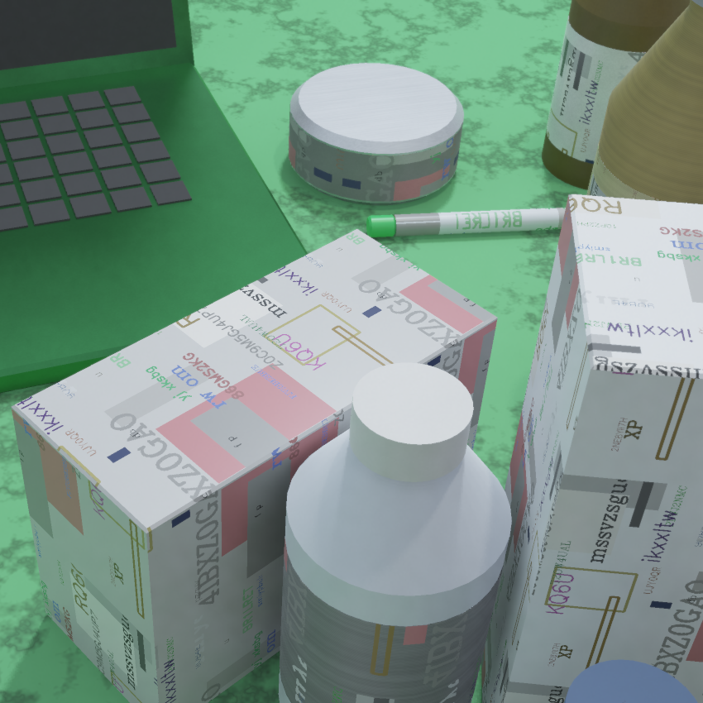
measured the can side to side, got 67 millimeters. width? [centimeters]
6.7 centimetres
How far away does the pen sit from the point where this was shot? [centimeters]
about 46.9 centimetres
